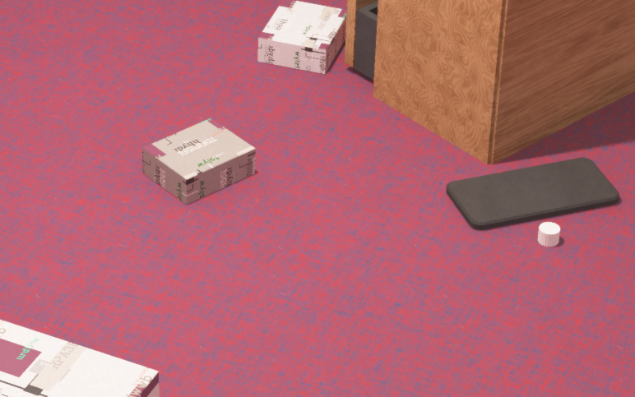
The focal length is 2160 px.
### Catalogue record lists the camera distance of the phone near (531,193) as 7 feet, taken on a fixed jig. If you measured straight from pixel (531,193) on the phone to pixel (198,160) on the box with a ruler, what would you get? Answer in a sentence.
Going straight from pixel (531,193) on the phone to pixel (198,160) on the box covers 1 foot.

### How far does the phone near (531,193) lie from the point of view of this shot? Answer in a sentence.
The phone near (531,193) sits 7 feet from the camera.

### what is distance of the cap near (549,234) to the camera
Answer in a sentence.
Seen from the camera, the cap near (549,234) lies at a depth of 7 feet.

